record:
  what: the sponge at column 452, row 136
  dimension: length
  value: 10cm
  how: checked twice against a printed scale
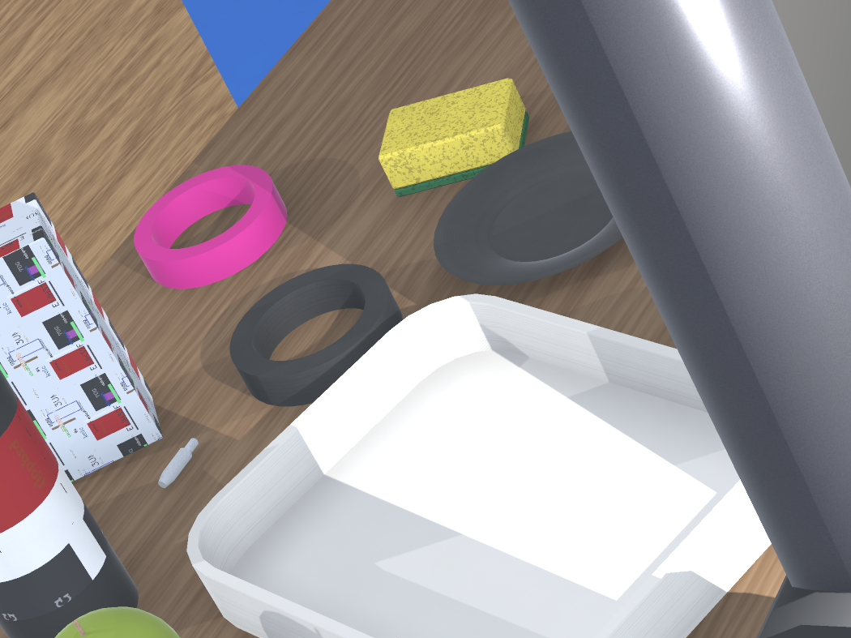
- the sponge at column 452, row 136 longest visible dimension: 10cm.
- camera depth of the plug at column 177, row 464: 160cm.
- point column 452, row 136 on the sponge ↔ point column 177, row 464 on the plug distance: 28cm.
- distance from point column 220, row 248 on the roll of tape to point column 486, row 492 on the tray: 34cm.
